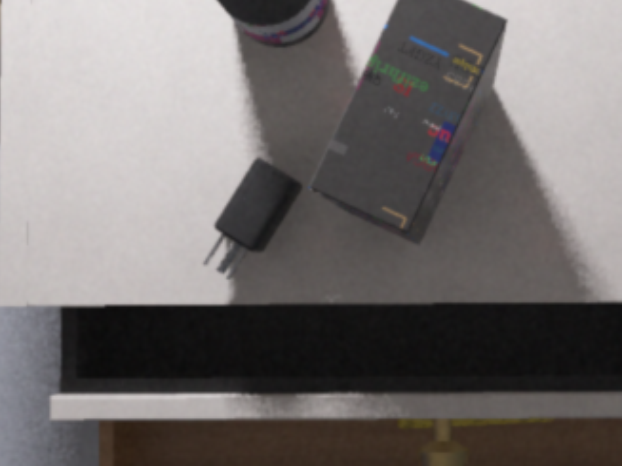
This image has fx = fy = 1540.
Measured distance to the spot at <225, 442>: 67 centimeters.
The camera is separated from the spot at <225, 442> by 67 centimeters.
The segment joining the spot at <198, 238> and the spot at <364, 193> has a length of 16 centimeters.
